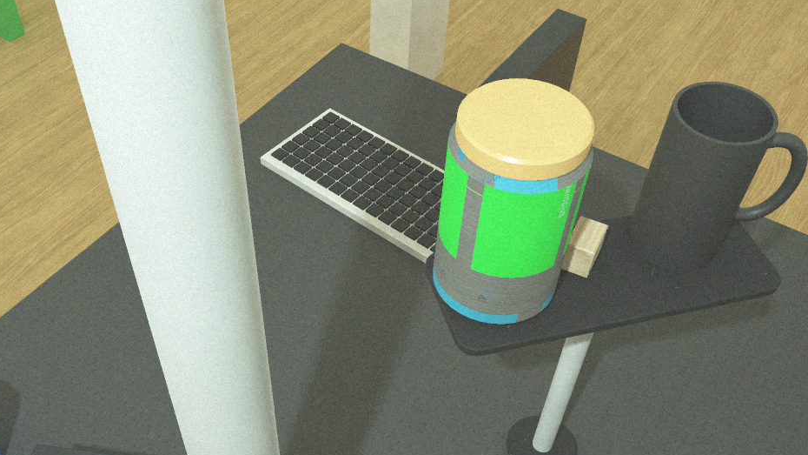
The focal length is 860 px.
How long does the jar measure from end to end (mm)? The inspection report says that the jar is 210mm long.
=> Along its longest axis, the jar measures 210mm.
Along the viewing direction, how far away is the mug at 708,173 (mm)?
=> The mug at 708,173 is at a depth of 737mm.
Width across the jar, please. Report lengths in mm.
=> Measured across, the jar comes to 111mm.
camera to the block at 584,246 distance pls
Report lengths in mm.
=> Relative to the camera, the block at 584,246 sits at a depth of 799mm.
